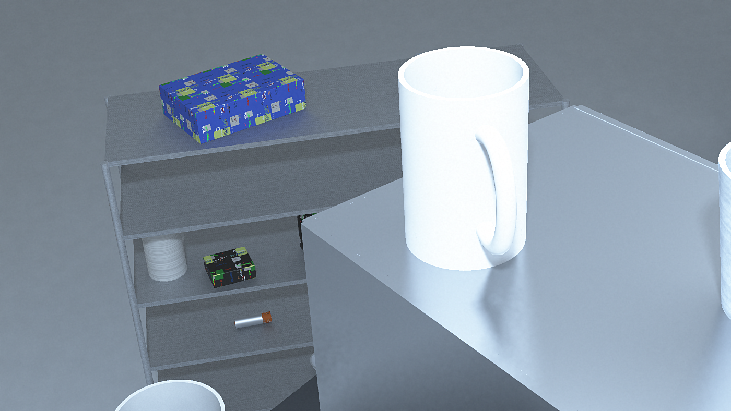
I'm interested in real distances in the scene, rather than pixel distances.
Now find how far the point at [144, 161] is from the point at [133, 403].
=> 1011 millimeters
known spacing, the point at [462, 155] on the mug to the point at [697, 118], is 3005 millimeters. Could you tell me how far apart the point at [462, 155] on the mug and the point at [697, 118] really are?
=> 3005 millimeters
